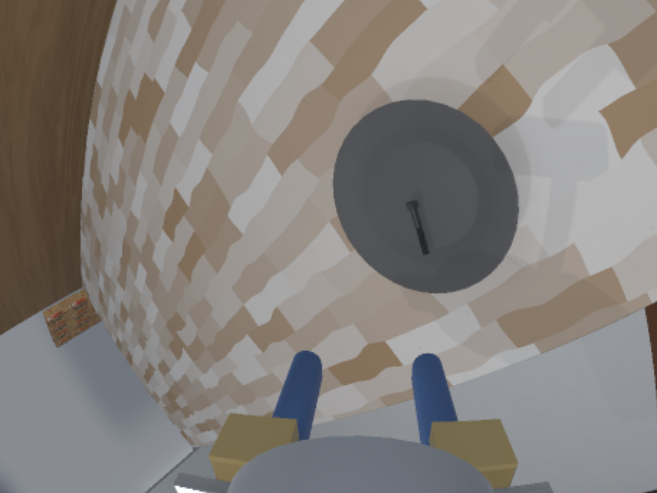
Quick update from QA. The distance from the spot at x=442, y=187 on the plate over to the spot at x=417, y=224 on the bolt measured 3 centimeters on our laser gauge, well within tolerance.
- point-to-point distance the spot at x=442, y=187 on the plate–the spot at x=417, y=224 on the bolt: 3 centimeters
